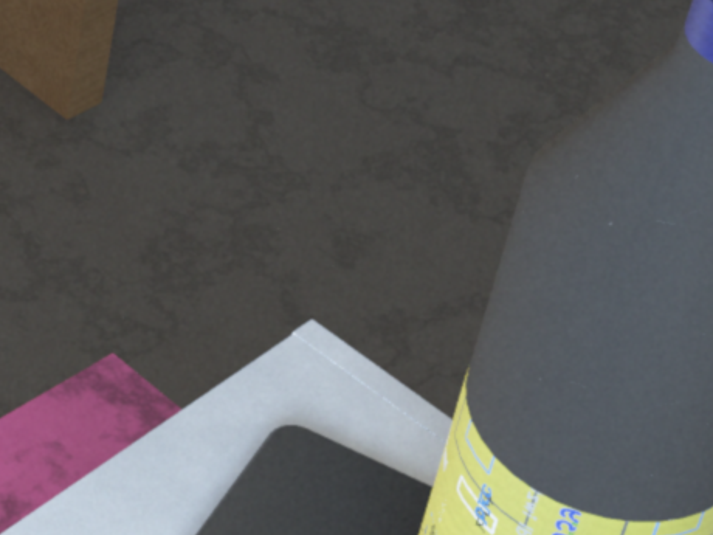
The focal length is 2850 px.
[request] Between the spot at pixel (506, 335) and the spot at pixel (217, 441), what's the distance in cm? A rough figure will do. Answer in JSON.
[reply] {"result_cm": 24}
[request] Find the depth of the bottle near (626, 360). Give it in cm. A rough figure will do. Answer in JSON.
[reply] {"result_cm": 77}
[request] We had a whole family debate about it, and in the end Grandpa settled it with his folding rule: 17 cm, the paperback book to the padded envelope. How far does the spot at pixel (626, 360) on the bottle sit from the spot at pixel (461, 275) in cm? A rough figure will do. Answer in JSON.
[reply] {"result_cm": 225}
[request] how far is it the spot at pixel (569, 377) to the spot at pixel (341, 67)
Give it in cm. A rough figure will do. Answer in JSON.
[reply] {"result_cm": 248}
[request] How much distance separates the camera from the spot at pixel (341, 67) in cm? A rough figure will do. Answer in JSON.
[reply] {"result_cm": 325}
